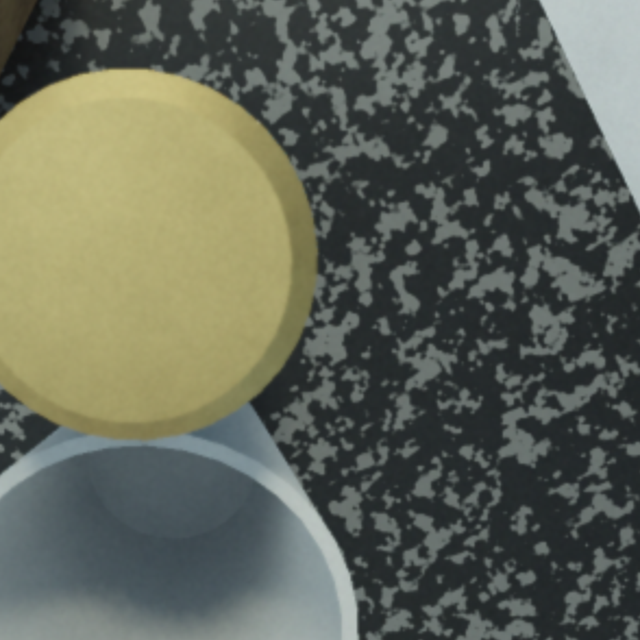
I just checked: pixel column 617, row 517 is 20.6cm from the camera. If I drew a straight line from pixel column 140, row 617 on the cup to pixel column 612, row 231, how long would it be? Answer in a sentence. The Euclidean distance from pixel column 140, row 617 on the cup to pixel column 612, row 231 measures 12.7cm.
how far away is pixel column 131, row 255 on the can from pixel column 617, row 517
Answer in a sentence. Between pixel column 131, row 255 on the can and pixel column 617, row 517, the distance is 15.7cm.
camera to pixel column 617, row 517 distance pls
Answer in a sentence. The camera sees pixel column 617, row 517 at a depth of 20.6cm.
